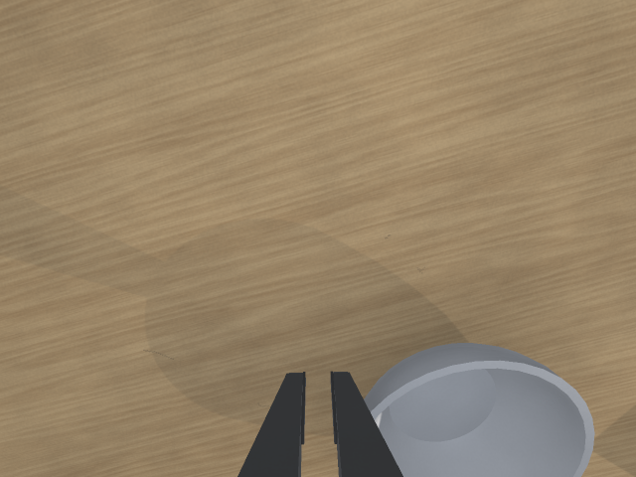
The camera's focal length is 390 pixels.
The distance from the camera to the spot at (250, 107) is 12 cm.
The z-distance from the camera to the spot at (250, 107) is 12 cm.
